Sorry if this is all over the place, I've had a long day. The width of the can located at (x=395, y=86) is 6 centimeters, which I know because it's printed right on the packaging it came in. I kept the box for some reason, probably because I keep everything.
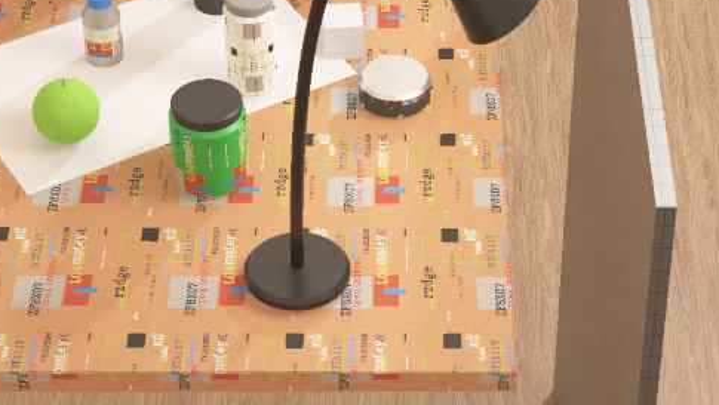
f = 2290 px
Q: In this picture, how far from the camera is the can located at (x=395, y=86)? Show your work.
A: Actual size ≈ 6.0 cm (given)
Edges: (359, 86), (430, 86)
Size in the image = 430 - 359 = 71 px
Distance = focal length × actual size / size in the image = 2290 × 6.0 / 71 = 193.5 cm
